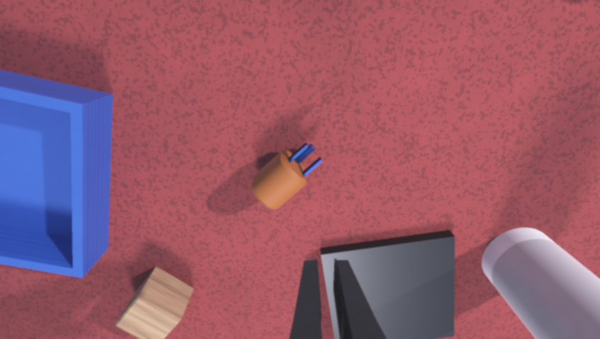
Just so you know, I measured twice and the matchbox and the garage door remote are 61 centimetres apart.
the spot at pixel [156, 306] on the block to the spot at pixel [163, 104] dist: 14 centimetres
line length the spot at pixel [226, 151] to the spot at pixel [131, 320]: 14 centimetres
